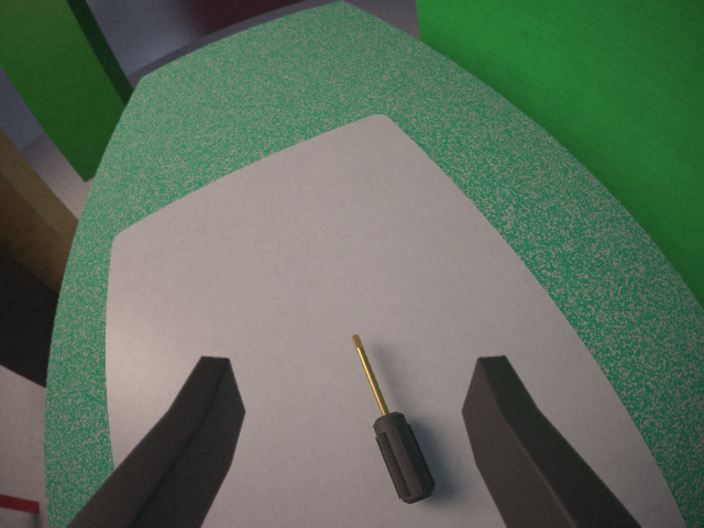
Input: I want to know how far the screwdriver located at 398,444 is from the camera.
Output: The camera sees the screwdriver located at 398,444 at a depth of 17.6 cm.
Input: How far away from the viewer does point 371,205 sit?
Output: The distance between the lens and point 371,205 is 31 cm.
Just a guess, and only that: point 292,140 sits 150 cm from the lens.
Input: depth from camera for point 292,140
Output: The range from the camera to point 292,140 is 39.6 cm.
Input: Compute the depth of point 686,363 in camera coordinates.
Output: Point 686,363 sits 17.1 cm from the camera.
